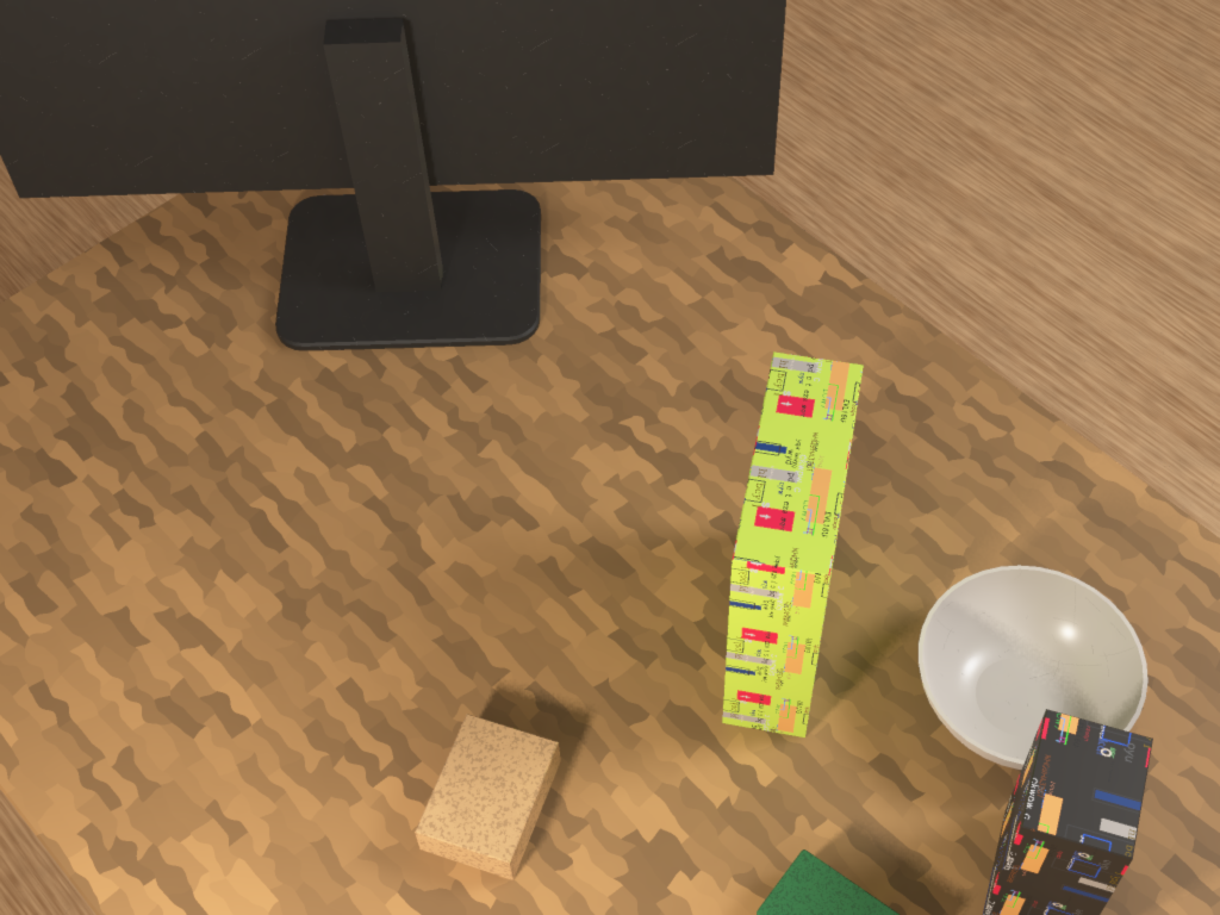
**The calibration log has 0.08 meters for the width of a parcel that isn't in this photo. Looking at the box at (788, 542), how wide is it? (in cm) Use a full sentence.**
The box at (788, 542) has a width of 5.9 centimeters.

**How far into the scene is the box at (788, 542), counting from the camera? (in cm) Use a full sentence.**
In camera coordinates, the box at (788, 542) has a depth of 103.5 centimeters.

